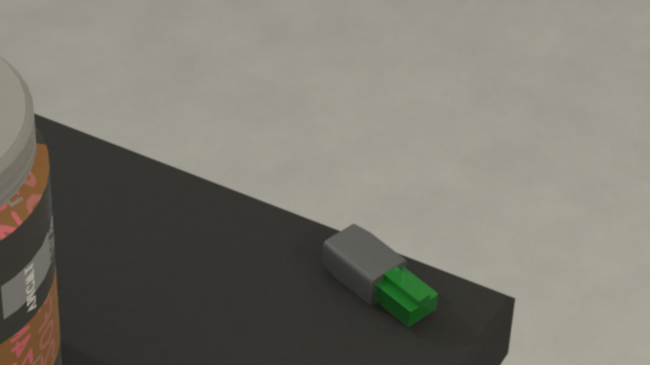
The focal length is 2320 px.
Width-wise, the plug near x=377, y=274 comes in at 1.7 cm.
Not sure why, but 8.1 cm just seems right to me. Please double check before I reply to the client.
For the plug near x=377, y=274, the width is 1.7 cm.
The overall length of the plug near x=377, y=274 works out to 3.8 cm.
